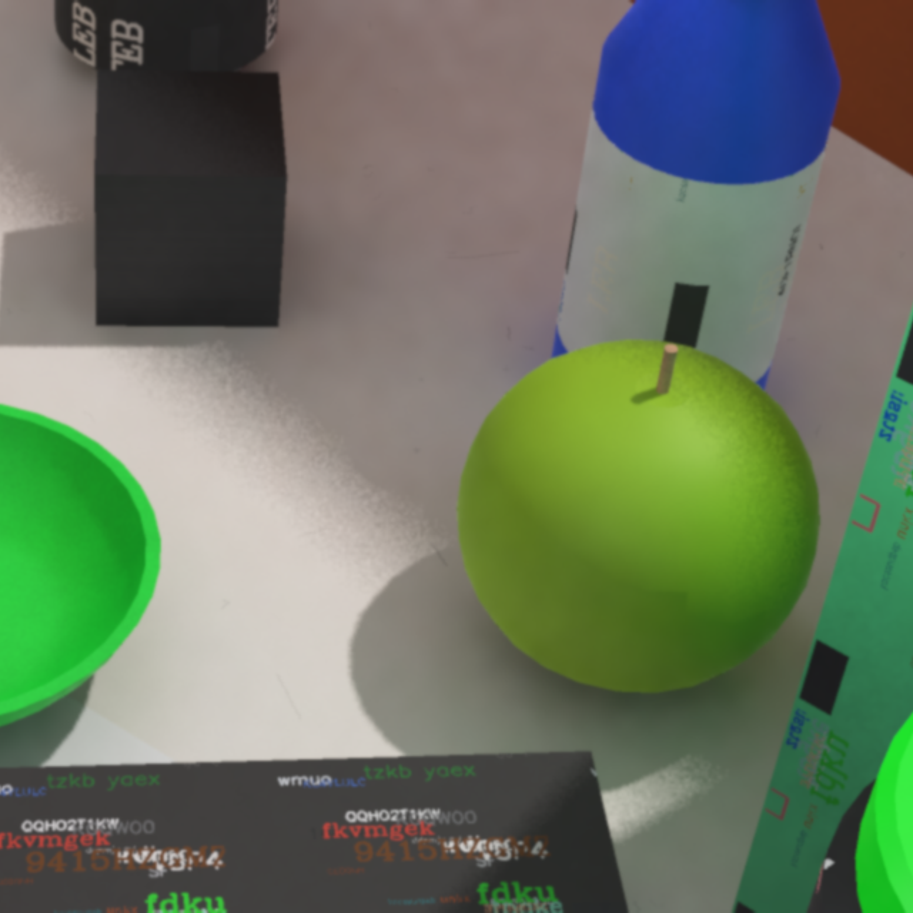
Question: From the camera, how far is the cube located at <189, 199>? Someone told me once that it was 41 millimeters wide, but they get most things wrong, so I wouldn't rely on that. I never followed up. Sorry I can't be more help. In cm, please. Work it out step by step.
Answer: Actual span ≈ 4.4 cm
Opposite edges: (94, 198), (285, 199)
Apparent span = √((285 − 94)² + (199 − 198)²) = 191 px
Focal length ≈ 2230 px
Distance = focal length × actual span ÷ apparent span = 2230 × 4.4 ÷ 191 = 51.4 cm
